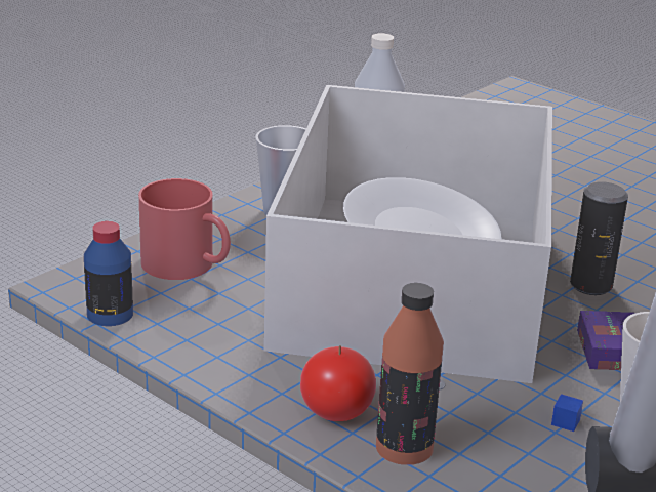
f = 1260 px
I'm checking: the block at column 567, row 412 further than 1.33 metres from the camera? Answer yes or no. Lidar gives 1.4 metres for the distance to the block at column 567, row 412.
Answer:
Yes.
